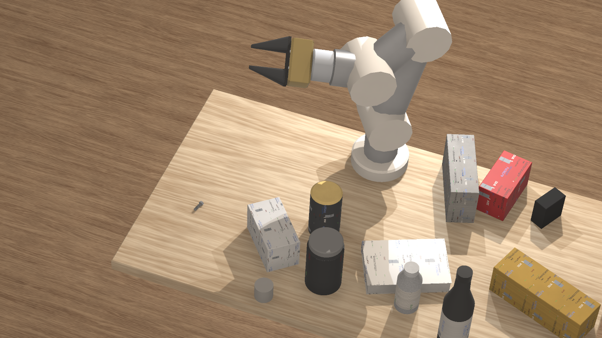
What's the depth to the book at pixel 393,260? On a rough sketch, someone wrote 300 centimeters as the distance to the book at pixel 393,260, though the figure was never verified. ~306 centimeters
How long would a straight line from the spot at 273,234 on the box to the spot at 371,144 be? ~30 centimeters
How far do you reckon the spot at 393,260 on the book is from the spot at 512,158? ~37 centimeters
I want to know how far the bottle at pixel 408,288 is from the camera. ~294 centimeters
